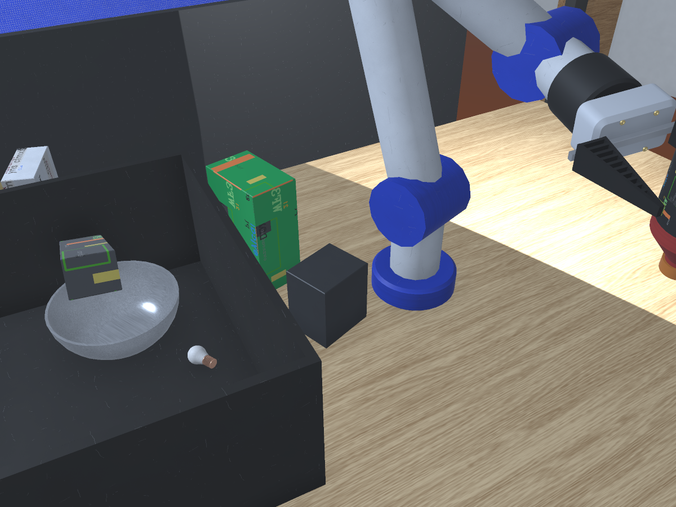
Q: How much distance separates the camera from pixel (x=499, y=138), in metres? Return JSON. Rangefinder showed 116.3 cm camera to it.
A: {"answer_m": 1.163}
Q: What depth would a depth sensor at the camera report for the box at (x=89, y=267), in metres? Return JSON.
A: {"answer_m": 0.565}
